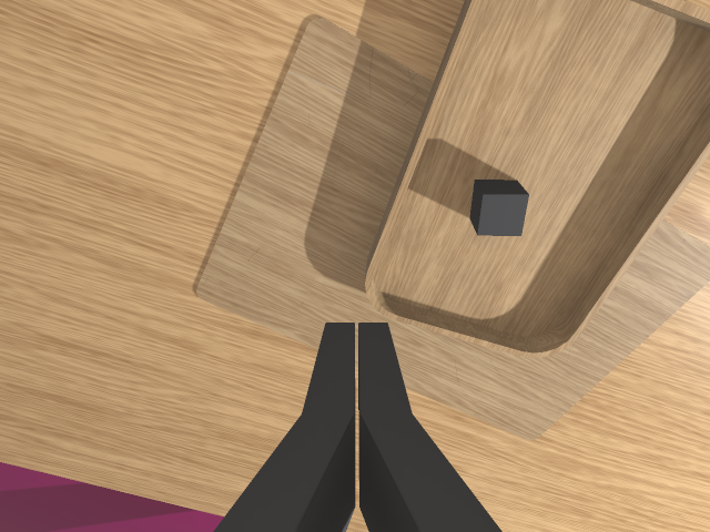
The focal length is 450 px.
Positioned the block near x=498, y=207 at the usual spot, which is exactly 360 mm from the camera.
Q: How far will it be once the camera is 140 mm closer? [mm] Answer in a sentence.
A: Going by the figure you gave, it's 220 mm.
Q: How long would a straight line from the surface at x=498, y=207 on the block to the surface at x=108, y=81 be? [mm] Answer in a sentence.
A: The straight-line distance between the surface at x=498, y=207 on the block and the surface at x=108, y=81 is 329 mm.
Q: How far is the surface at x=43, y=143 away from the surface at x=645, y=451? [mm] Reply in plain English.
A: Straight-line distance, the surface at x=43, y=143 to the surface at x=645, y=451: 718 mm.
